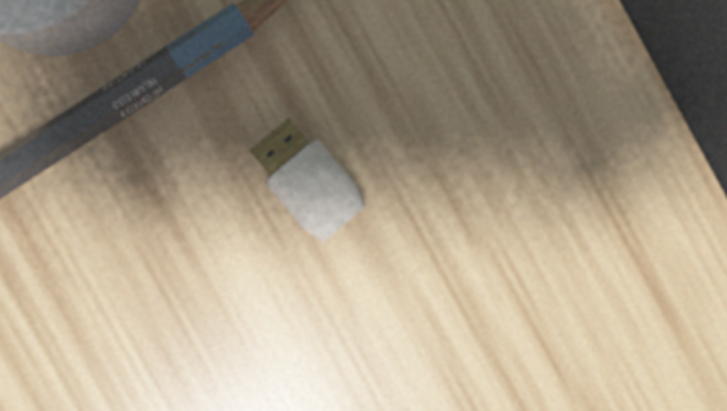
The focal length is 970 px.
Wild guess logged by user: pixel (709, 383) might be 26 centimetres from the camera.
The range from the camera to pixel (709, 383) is 27.8 centimetres.
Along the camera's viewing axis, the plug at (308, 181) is 26 centimetres out.
